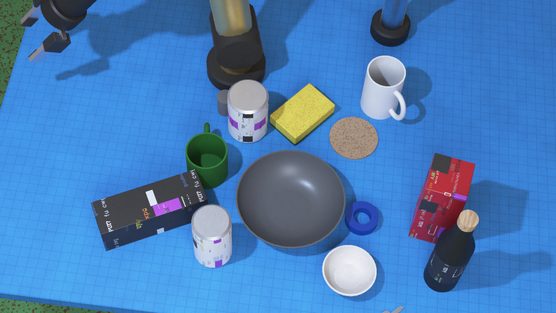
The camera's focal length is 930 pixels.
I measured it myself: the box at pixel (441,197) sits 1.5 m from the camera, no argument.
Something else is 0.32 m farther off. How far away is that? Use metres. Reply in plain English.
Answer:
It works out to 1.82 m.
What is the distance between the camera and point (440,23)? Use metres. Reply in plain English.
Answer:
1.89 m.
